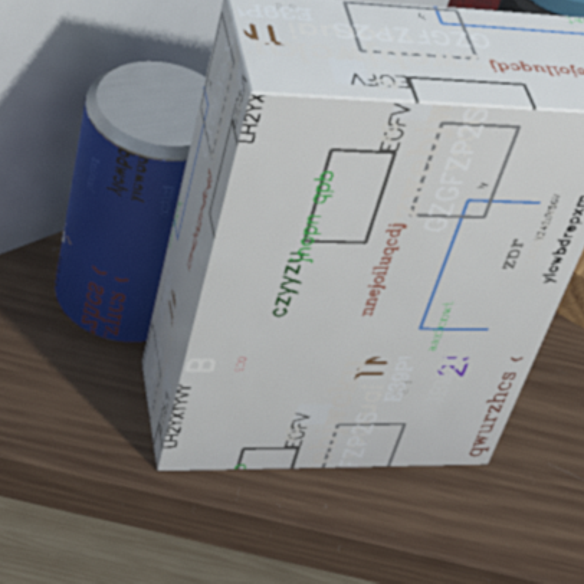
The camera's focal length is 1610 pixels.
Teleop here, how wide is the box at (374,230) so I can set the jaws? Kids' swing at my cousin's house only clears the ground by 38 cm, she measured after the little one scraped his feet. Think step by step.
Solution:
Distance ≈ 67.1 cm
Edge pixels: (173, 228), (577, 259)
Size in pixels = √((577 − 173)² + (259 − 228)²) = 405 px
Actual size = distance × size in pixels ÷ focal length = 67.1 × 405 ÷ 1610 = 16.9 cm
